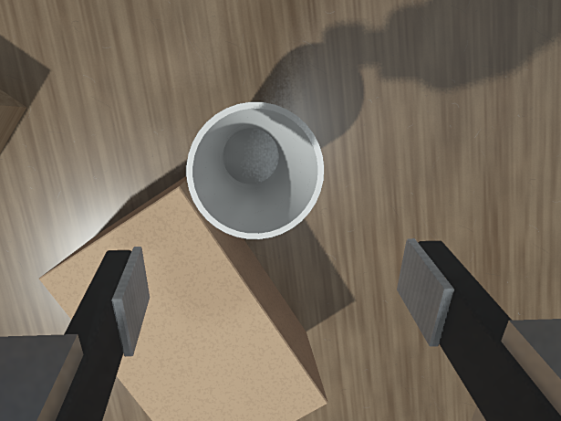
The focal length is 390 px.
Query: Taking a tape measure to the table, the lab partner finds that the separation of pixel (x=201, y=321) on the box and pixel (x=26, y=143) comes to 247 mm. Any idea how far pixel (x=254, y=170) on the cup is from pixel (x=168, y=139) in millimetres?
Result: 89
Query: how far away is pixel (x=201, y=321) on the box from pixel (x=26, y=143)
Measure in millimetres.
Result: 247
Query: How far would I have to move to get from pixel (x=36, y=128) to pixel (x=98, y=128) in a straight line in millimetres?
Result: 59
